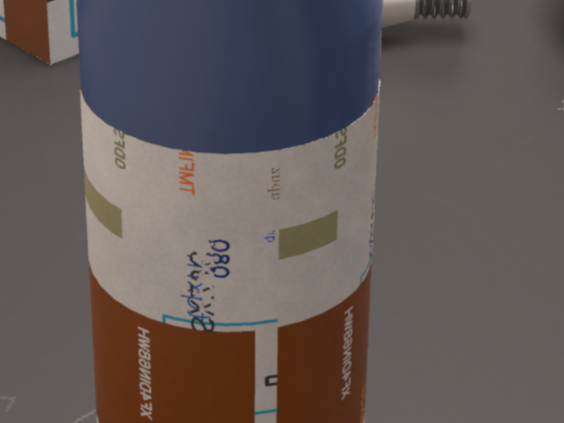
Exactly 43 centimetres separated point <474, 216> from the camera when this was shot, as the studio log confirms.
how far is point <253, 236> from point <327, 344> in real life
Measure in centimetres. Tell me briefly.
3 centimetres
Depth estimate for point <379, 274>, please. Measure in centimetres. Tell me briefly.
That's 41 centimetres.
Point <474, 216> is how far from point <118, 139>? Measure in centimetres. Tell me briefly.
16 centimetres
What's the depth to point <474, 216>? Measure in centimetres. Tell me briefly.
I'll go with the given 43 centimetres.
